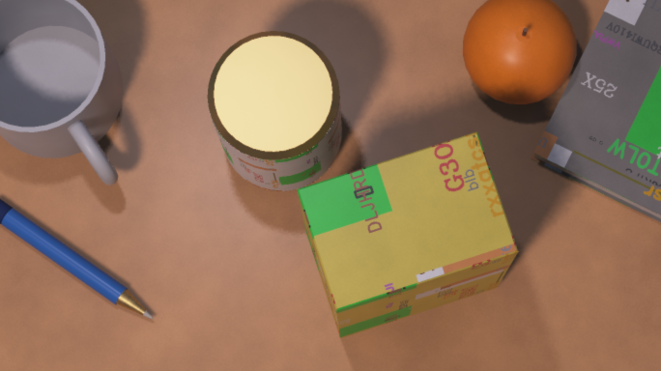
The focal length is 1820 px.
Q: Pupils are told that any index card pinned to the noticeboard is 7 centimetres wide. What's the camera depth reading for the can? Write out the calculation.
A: Actual size ≈ 7.2 cm
Endpoints: (210, 115), (340, 106)
Size in pixels = sqrt((340 - 210)^2 + (115 - 106)^2) = 130 px
Depth = focal length * actual size / size in pixels = 1820 * 7.2 / 130 = 100.8 cm
